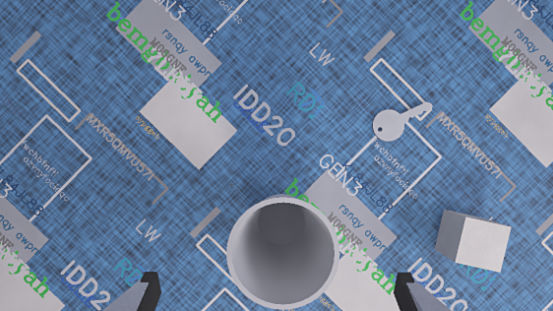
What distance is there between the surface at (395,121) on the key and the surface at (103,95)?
247 mm
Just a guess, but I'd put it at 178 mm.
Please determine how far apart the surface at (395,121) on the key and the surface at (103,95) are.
247 mm
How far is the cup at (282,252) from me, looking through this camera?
282 mm
